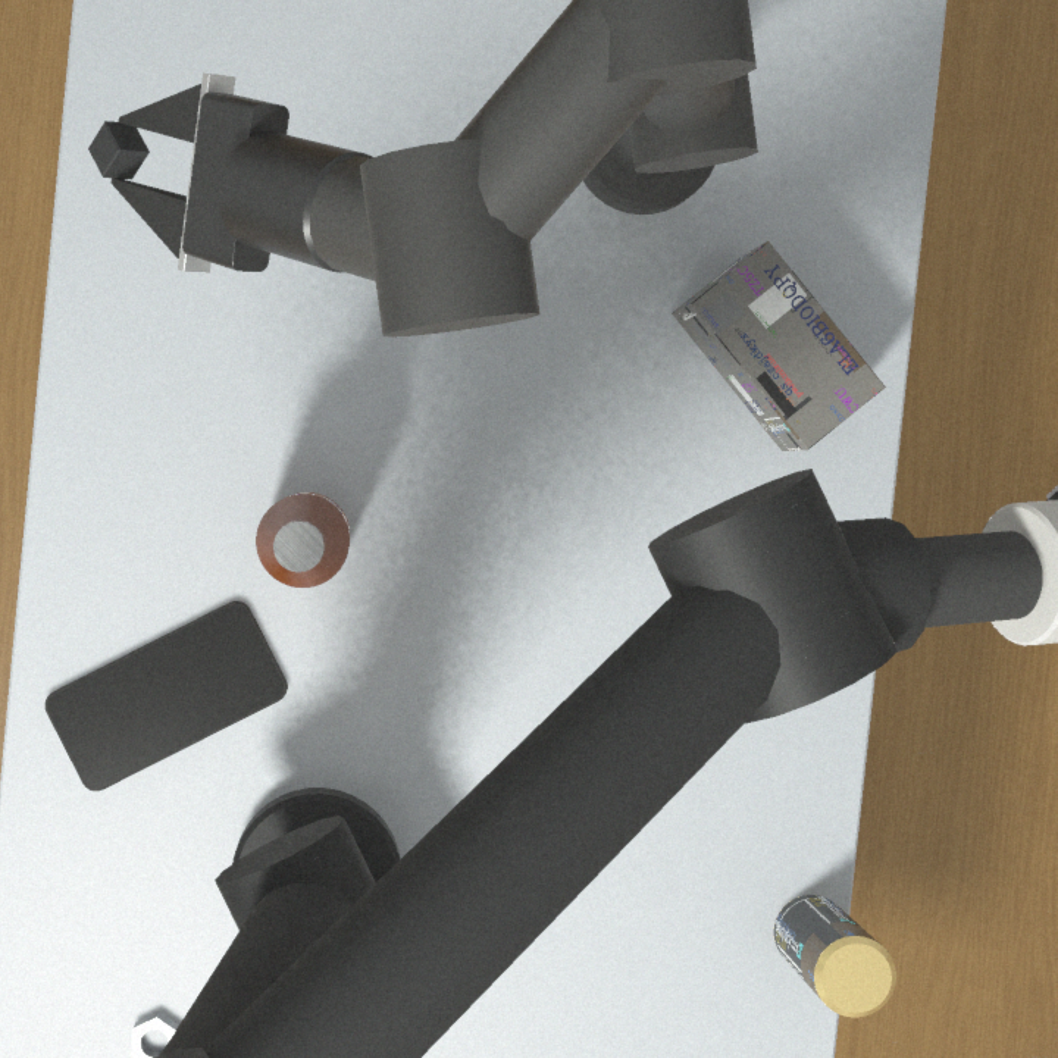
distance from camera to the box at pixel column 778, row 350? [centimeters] 133.2
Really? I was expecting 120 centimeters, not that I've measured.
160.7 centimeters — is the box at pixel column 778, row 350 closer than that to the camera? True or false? true
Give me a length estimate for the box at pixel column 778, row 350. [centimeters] 12.7
